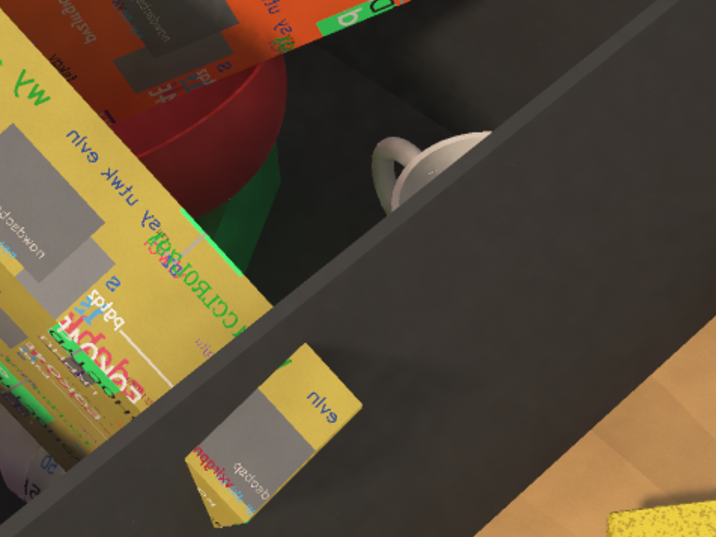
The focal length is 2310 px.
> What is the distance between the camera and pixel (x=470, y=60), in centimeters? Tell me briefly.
Maybe 105.4 cm.
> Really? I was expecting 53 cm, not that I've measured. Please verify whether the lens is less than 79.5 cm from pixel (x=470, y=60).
No
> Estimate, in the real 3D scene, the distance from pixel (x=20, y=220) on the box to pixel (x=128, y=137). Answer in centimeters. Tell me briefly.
The distance is about 28.2 cm.
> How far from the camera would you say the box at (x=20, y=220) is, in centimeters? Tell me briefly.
74.1 cm from the camera.
